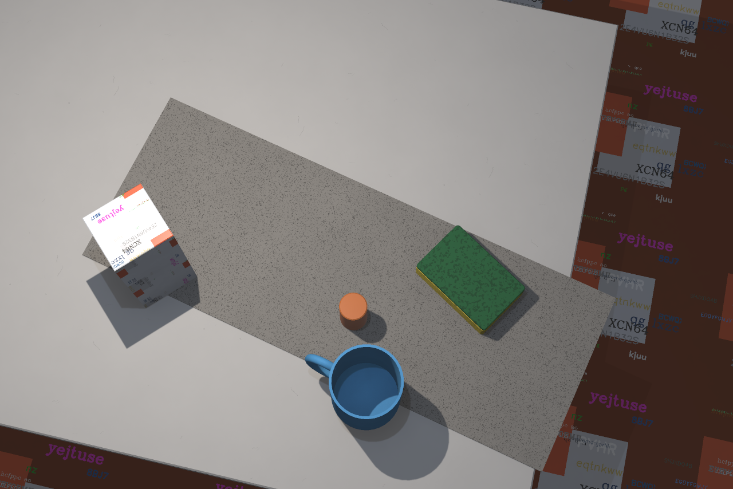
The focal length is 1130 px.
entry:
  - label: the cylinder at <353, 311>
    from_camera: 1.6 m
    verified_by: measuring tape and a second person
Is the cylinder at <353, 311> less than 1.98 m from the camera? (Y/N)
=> Y
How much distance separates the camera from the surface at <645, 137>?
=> That's 2.75 m.
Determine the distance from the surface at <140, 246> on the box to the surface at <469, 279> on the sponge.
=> Straight line: 0.48 m.
